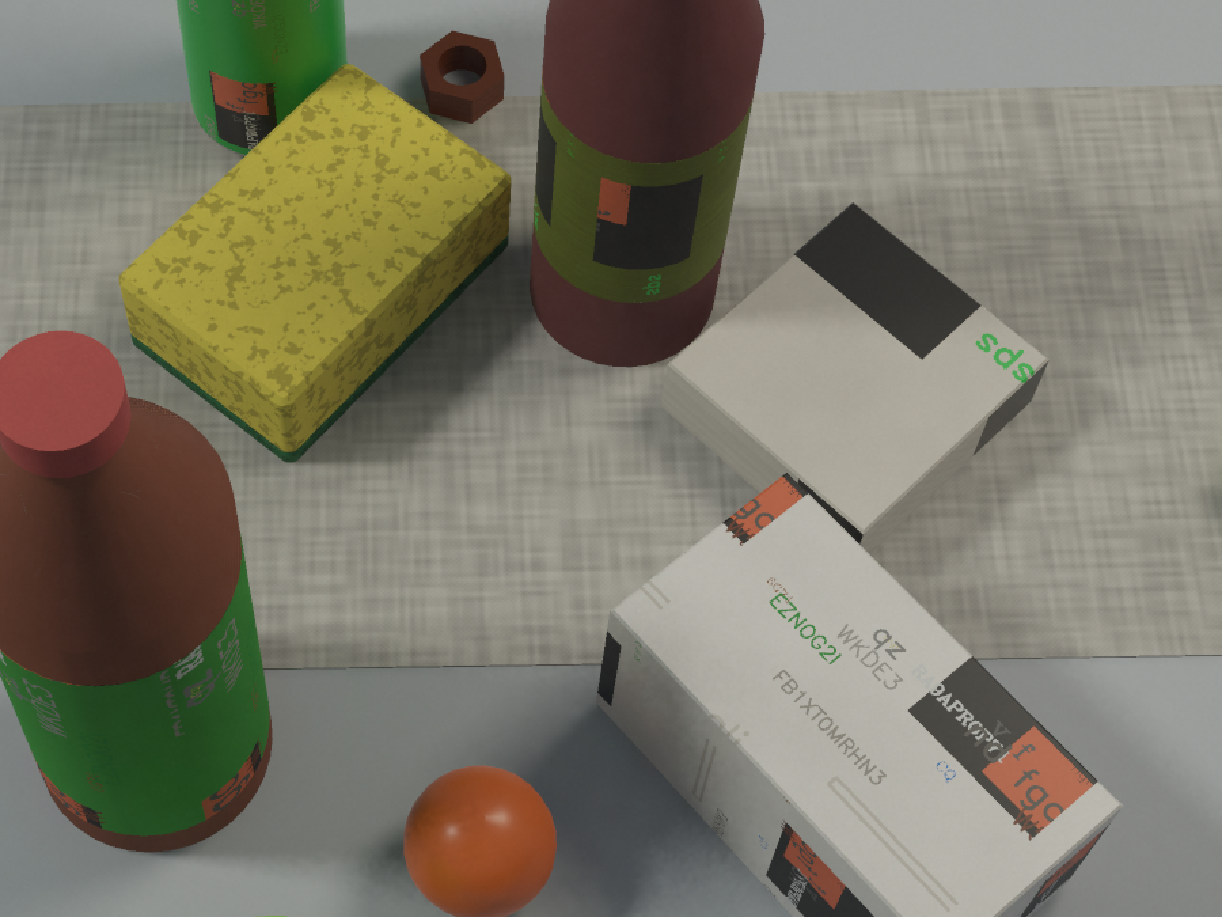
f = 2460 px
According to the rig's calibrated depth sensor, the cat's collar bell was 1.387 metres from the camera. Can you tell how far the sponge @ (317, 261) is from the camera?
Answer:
About 0.756 metres
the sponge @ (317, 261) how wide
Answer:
About 0.078 metres
